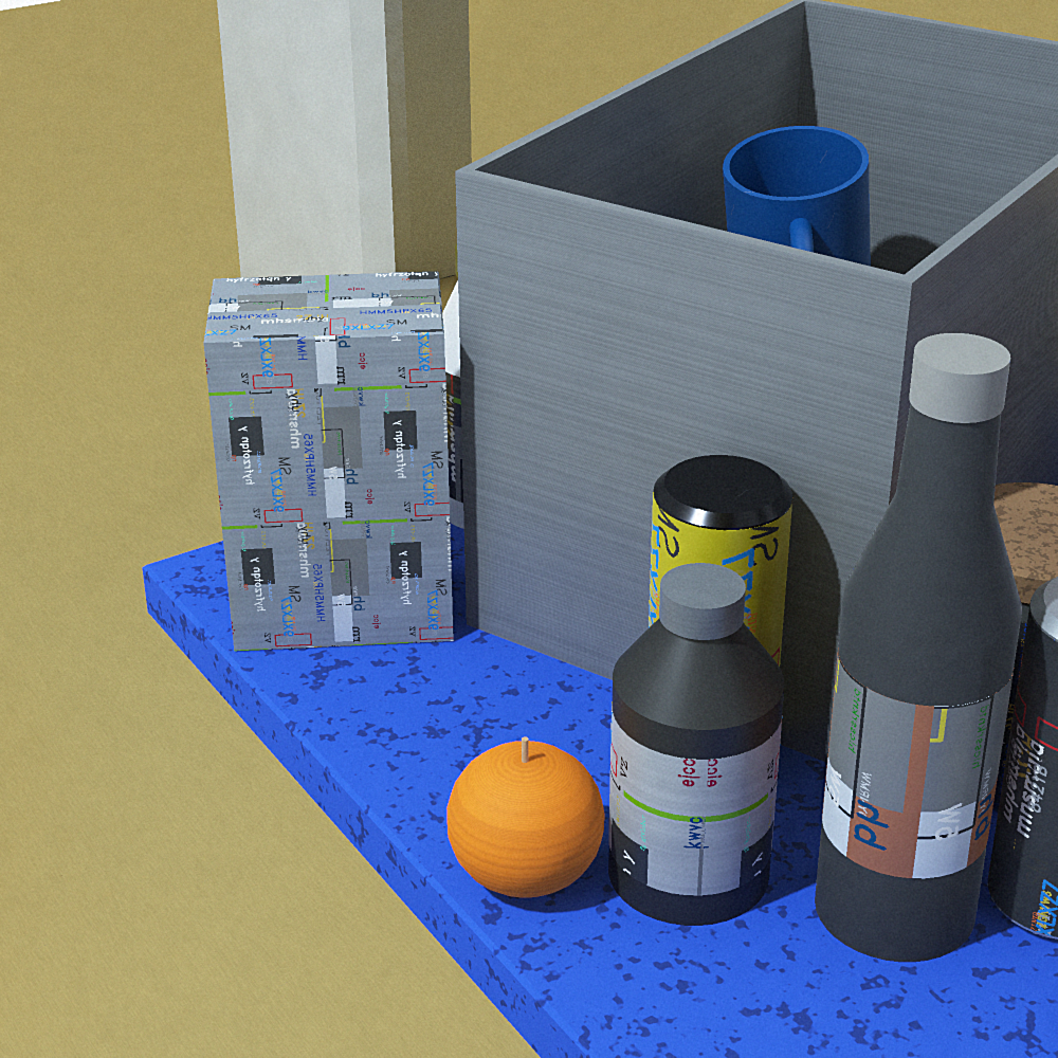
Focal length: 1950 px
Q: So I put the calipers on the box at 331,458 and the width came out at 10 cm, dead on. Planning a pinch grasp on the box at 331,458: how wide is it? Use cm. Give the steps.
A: Physical size ≈ 10.0 cm (from the question)
No estimate is needed, so the answer is 10.0 cm.
